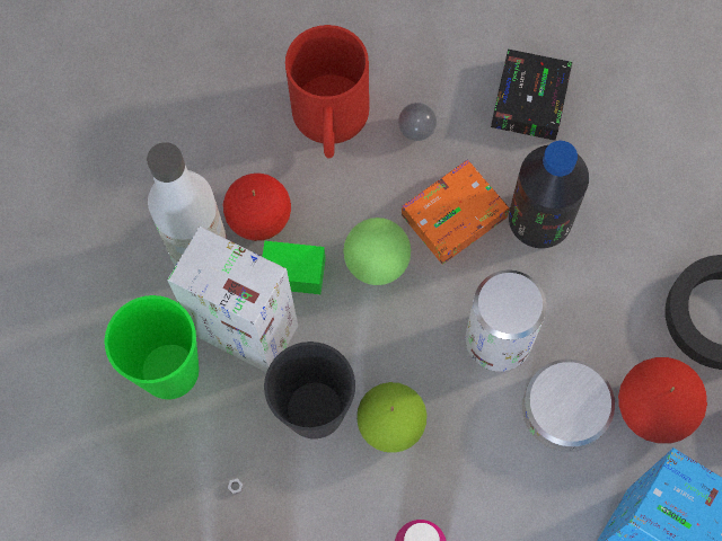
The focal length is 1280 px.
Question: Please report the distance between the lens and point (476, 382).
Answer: 1.256 metres

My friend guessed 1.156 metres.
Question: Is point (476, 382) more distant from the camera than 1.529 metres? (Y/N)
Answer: N

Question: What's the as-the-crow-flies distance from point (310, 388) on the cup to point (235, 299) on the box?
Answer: 0.184 metres

